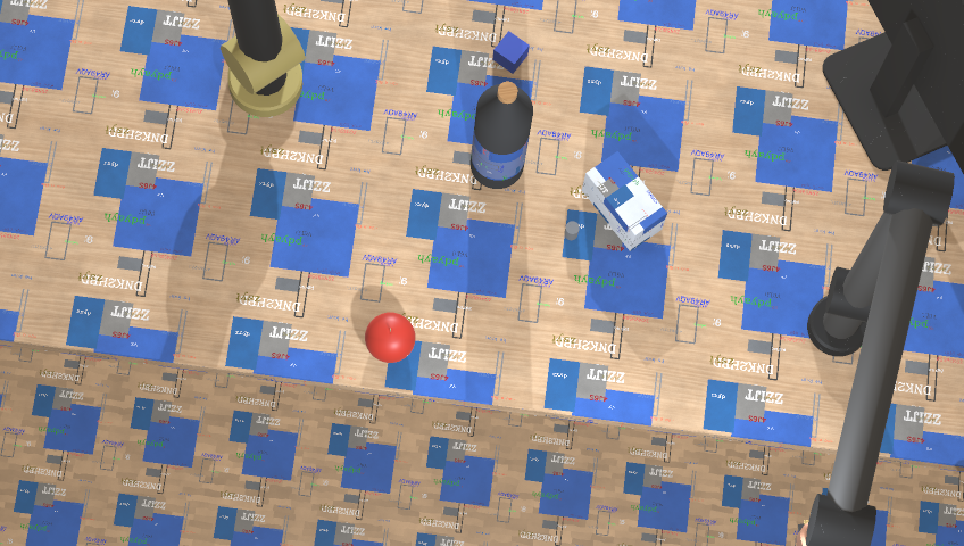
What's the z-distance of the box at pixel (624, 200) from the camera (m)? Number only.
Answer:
3.97
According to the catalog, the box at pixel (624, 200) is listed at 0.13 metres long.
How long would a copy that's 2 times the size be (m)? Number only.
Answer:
0.26
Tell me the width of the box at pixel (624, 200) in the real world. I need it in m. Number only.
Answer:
0.08
